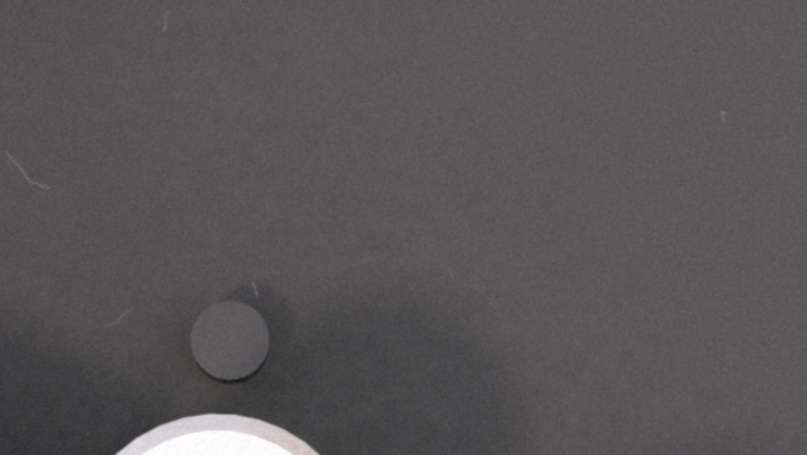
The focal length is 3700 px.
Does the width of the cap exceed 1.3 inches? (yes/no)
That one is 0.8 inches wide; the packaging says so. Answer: No.
